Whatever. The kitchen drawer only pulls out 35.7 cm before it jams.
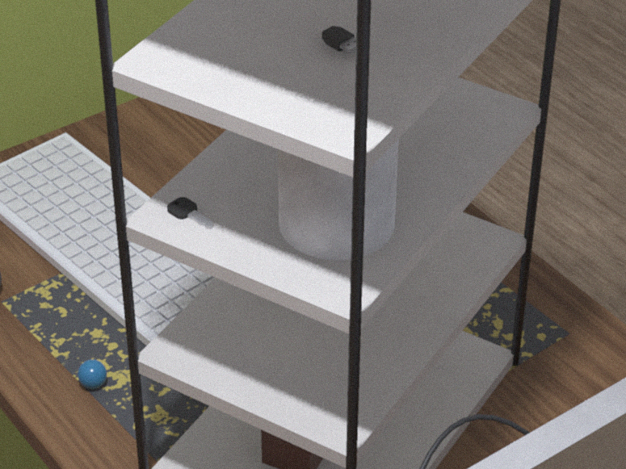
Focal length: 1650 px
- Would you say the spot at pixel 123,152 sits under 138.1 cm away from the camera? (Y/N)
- N
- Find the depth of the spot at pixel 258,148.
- 130.4 cm
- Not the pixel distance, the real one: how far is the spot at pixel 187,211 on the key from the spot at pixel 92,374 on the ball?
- 31.1 cm
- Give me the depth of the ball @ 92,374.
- 149.4 cm
